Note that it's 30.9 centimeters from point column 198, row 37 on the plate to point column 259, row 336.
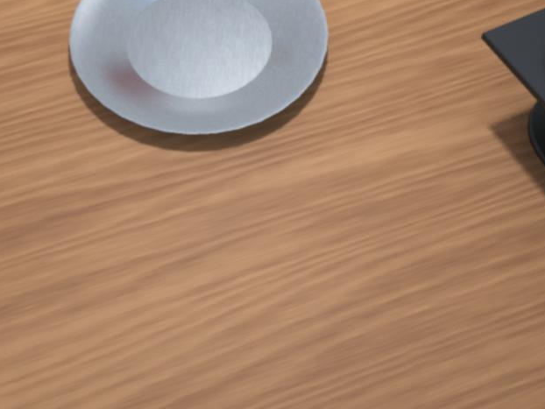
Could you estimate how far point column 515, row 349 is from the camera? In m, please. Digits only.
0.58
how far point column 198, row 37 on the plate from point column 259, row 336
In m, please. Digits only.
0.309
